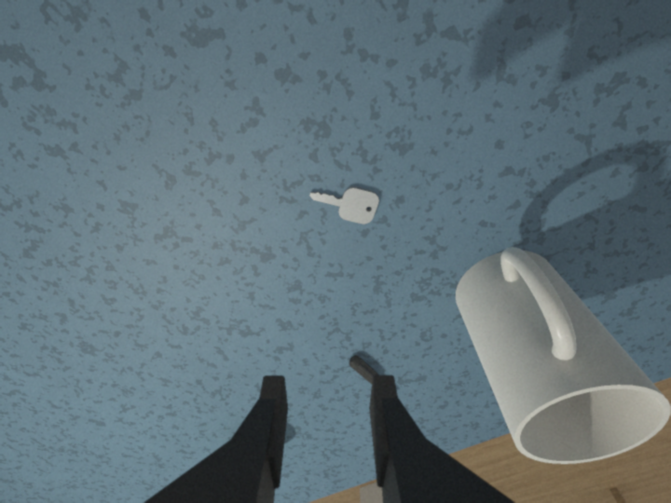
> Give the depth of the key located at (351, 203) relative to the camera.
230 mm
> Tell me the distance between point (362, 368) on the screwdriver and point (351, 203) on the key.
161 mm
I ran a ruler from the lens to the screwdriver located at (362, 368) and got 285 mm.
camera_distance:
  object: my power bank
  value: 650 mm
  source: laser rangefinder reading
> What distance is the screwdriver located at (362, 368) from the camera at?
285 mm
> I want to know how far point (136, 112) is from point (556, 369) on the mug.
246 mm
